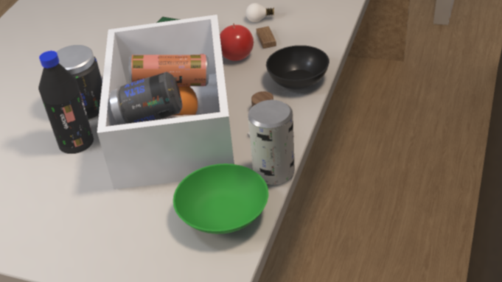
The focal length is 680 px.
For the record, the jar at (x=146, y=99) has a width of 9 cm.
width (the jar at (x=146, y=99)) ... 9 cm
